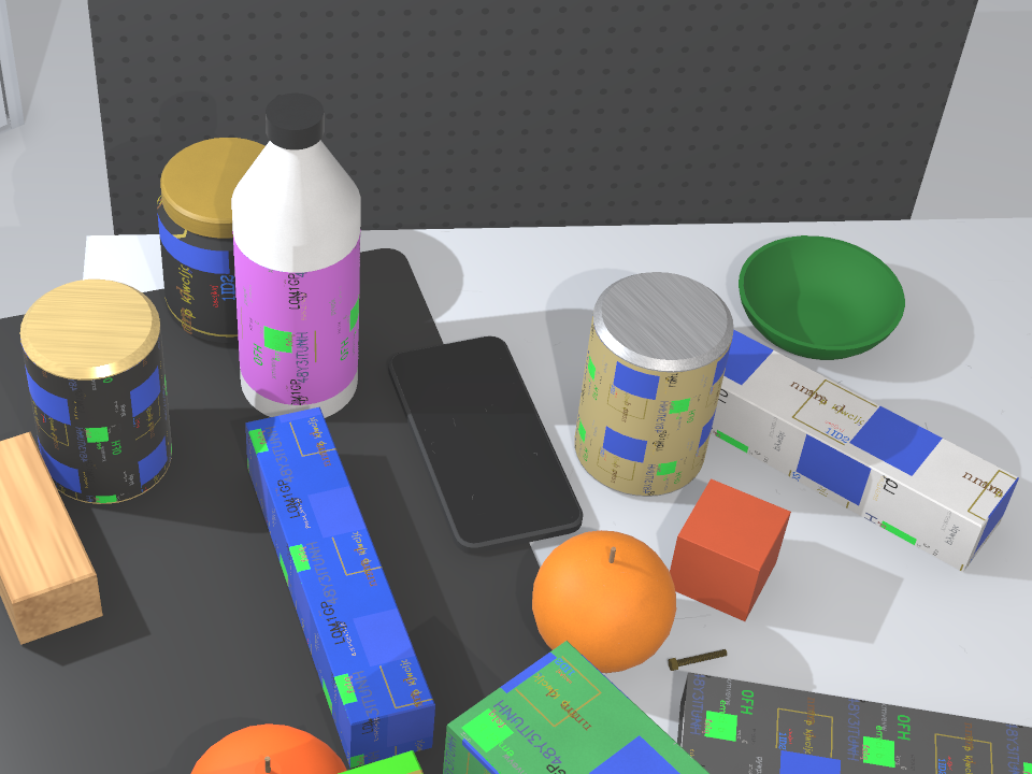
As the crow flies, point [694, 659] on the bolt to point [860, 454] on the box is 15.2 centimetres.
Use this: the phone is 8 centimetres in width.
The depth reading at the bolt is 104 centimetres.
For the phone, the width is 8 centimetres.
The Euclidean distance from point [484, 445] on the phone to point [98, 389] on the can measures 24.5 centimetres.
